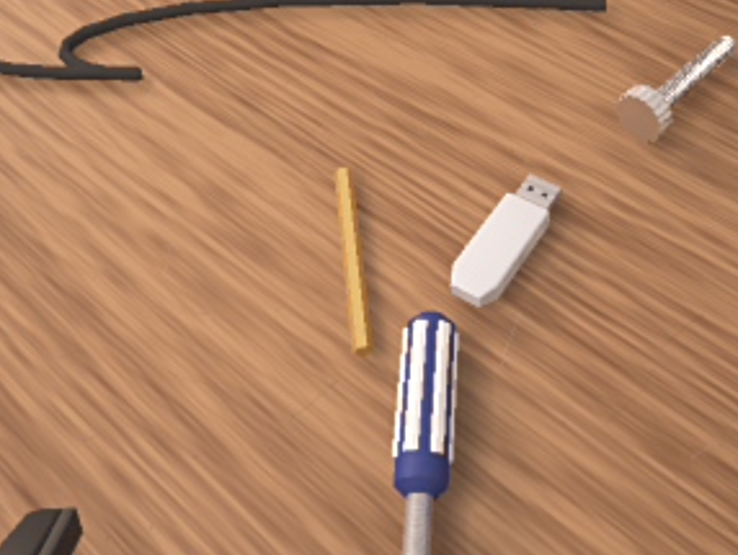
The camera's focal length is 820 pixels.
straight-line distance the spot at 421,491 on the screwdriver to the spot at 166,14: 230 mm
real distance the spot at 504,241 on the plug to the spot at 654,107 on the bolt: 71 mm
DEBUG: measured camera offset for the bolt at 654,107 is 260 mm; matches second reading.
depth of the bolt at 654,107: 260 mm
